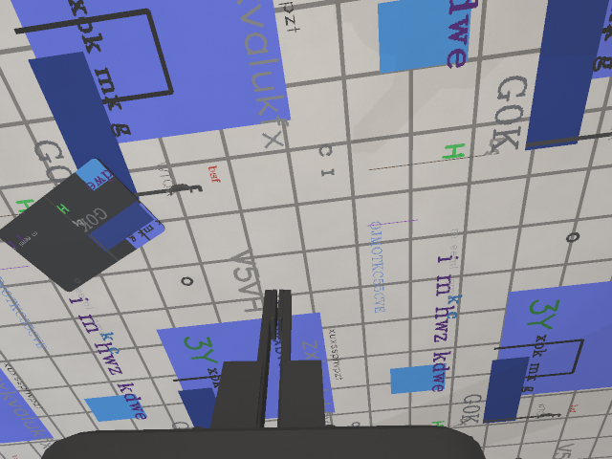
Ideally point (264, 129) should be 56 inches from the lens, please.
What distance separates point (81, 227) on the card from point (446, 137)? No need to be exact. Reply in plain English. Looks like 8 inches.
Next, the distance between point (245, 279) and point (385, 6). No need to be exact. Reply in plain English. It's about 7 inches.
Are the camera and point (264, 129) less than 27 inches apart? Yep.
